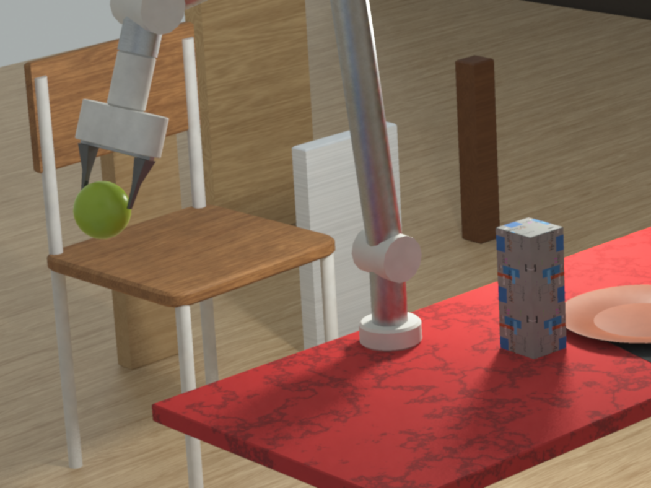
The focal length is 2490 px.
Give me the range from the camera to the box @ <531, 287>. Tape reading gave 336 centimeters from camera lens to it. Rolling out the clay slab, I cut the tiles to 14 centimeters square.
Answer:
336 centimeters
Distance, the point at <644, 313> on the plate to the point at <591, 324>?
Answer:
9 centimeters
